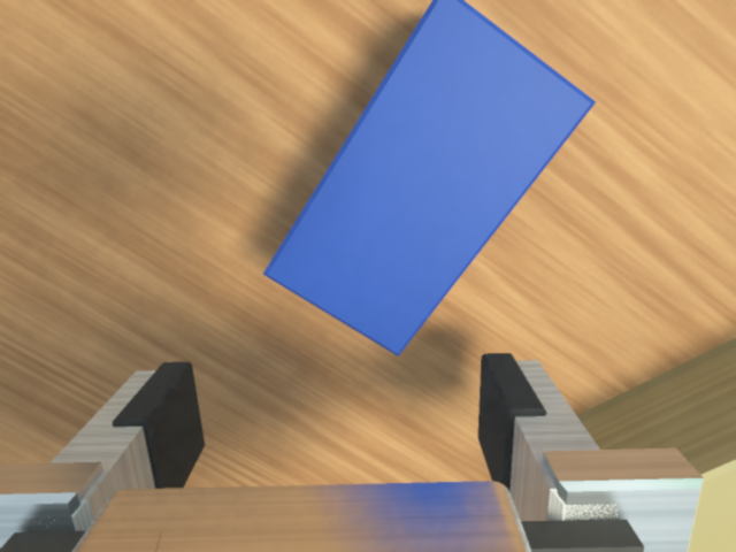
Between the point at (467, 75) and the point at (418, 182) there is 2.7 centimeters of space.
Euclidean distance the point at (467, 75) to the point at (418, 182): 2.7 centimeters
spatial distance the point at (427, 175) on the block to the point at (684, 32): 9 centimeters
